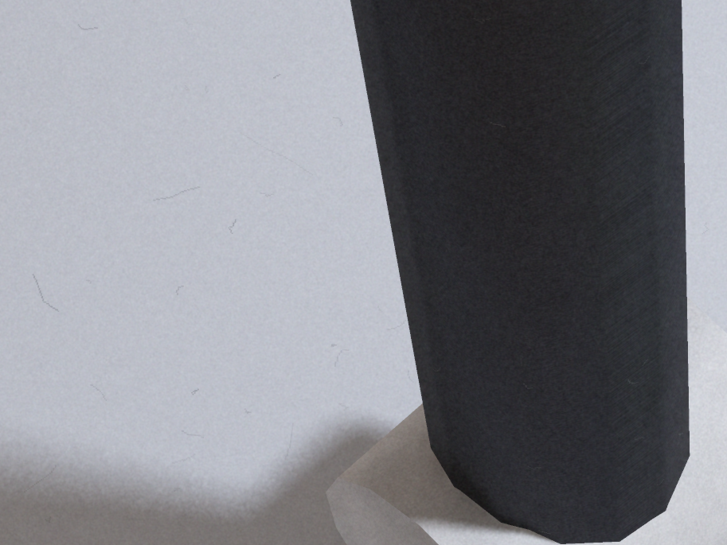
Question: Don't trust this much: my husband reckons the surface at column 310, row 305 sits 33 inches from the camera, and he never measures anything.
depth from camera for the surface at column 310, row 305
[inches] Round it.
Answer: That's 38 inches.

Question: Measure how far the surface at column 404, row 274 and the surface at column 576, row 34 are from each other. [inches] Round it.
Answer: They're about 5 inches apart.

